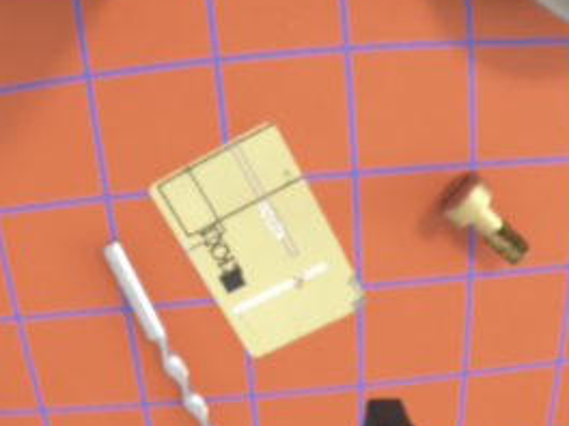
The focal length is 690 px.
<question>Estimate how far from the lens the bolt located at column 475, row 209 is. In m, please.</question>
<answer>In camera coordinates, the bolt located at column 475, row 209 has a depth of 0.247 meters.</answer>
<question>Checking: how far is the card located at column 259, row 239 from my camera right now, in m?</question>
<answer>The depth of the card located at column 259, row 239 is 0.268 meters.</answer>
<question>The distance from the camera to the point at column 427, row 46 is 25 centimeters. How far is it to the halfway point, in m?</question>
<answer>That would be 0.125 meters.</answer>
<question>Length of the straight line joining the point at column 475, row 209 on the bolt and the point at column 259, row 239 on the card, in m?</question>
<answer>The distance from the point at column 475, row 209 on the bolt to the point at column 259, row 239 on the card is 0.084 meters.</answer>
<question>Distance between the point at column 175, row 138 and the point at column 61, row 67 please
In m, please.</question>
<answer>In the real scene, the point at column 175, row 138 and the point at column 61, row 67 are separated by 0.051 meters, point to point.</answer>
